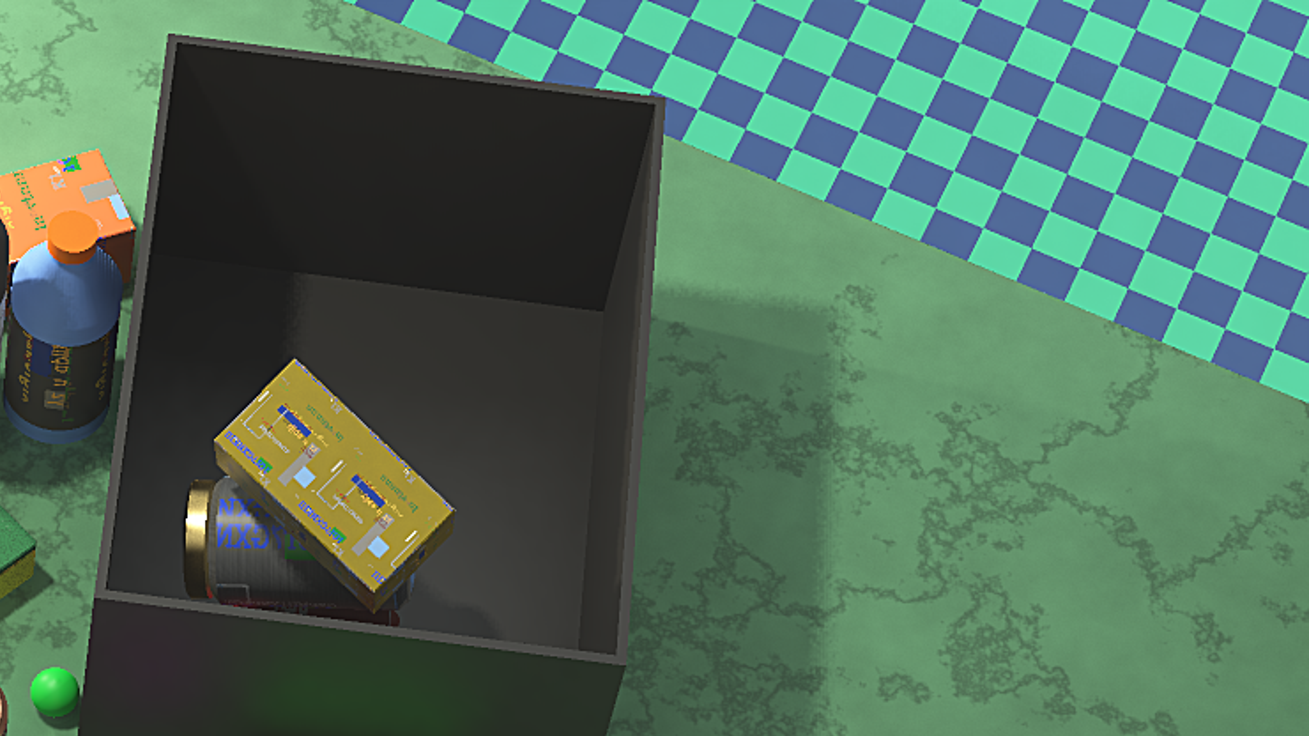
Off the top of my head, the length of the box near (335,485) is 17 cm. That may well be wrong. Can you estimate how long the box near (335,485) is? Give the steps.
Depth ≈ 304.9 cm
Endpoints: (250, 405), (419, 566)
Size in pixels = sqrt((419 - 250)^2 + (566 - 405)^2) = 233 px
Focal length ≈ 5370 px
Physical size = depth * size in pixels / focal length = 304.9 * 233 / 5370 = 13.2 cm
